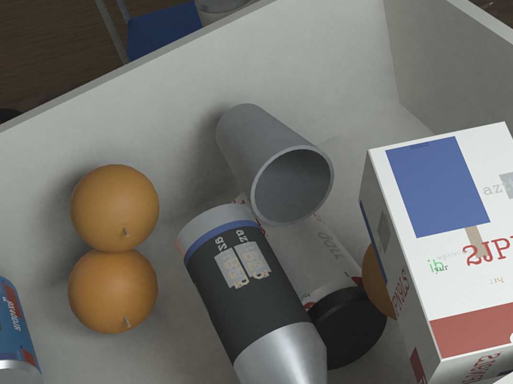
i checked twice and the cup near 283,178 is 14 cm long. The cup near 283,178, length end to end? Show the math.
Physical size ≈ 14.0 cm (as stated)
There's nothing to calculate: the length is 14.0 cm.
